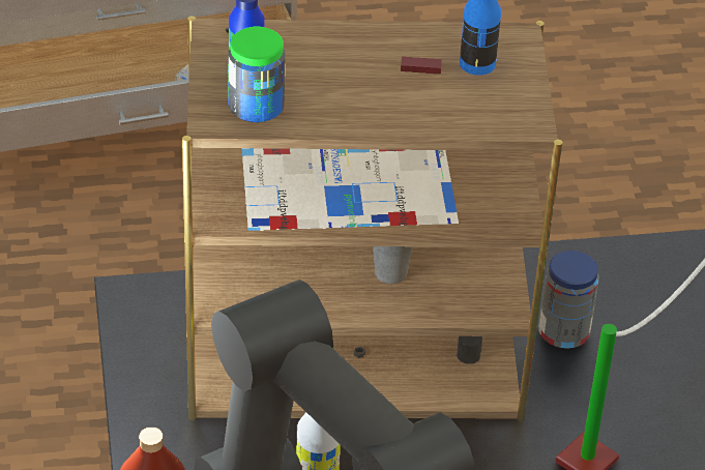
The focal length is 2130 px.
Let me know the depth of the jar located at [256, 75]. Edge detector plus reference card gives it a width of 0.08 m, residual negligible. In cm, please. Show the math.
True size ≈ 8.0 cm (given)
Endpoints: (228, 74), (284, 74)
Apparent size = 284 - 228 = 56 px
Depth = focal length × true size / apparent size = 2130 × 8.0 / 56 = 304.3 cm
